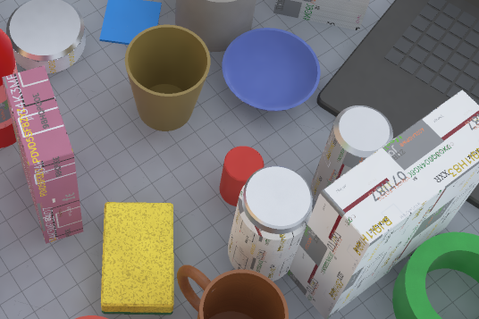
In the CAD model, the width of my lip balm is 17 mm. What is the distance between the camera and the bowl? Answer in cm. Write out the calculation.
True size ≈ 10.3 cm
Opposite edges: (222, 69), (319, 69)
Size in pixels = 319 - 222 = 97 px
Focal length ≈ 920 px
Depth = focal length · true size / size in pixels = 920 · 10.3 / 97 = 97.7 cm
